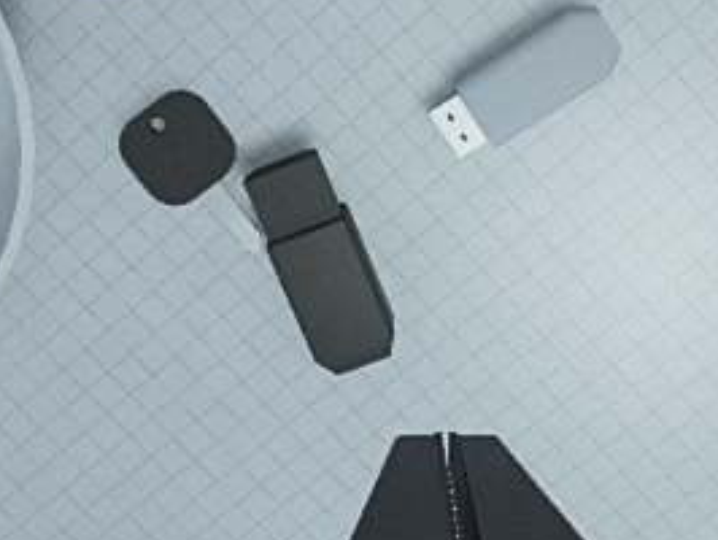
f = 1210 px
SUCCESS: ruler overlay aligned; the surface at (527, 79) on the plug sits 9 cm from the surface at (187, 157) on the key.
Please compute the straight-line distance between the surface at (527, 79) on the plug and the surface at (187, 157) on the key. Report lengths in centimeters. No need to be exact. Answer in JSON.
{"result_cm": 9}

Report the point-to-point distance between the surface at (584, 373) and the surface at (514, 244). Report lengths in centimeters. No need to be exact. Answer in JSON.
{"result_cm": 4}

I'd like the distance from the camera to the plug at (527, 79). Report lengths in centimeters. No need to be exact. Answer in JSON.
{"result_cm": 30}

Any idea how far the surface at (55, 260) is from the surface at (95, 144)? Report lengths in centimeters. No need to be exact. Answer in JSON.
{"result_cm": 4}

